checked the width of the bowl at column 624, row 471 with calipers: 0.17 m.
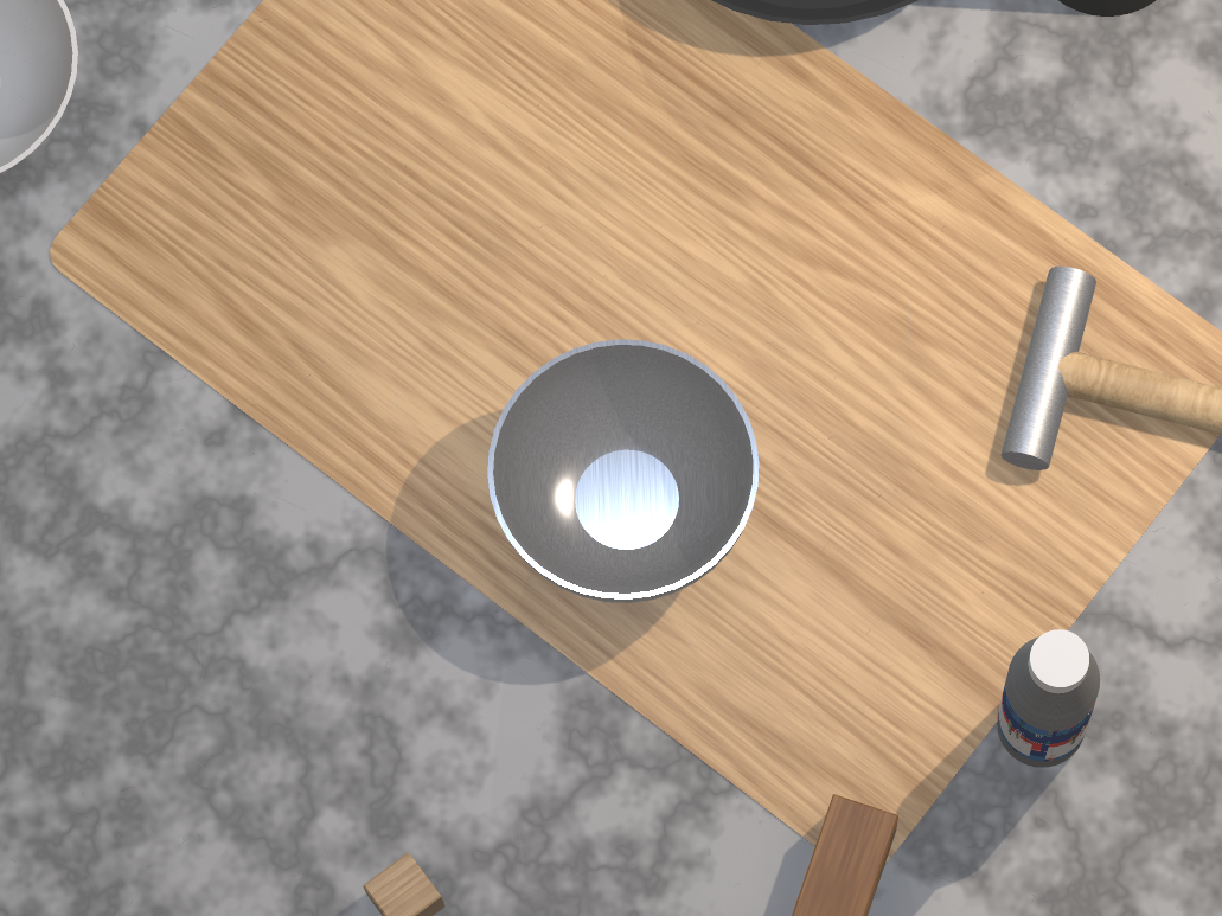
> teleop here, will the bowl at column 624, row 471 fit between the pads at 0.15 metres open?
no
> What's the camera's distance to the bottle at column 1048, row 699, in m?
roughly 2.49 metres
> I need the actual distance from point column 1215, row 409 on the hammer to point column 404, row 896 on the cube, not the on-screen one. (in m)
roughly 0.61 metres
